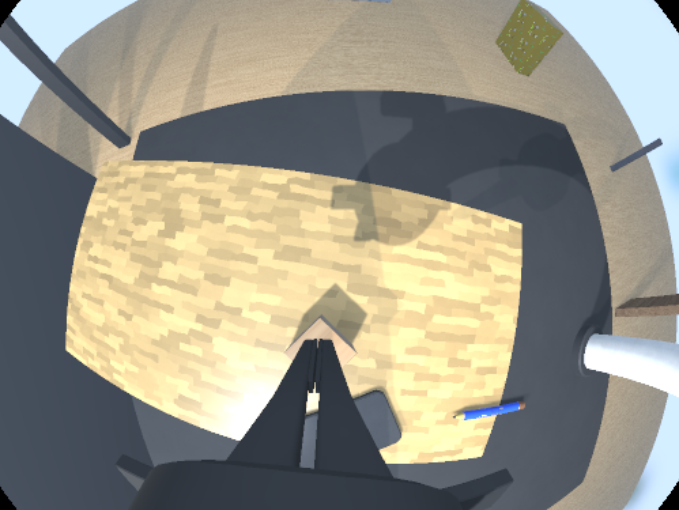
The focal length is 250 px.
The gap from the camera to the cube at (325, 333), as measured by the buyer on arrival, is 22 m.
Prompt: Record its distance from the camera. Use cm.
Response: About 22 centimeters, going by the photo. Is 22 m a typo?

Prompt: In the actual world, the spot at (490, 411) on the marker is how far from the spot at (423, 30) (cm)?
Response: 216 centimeters

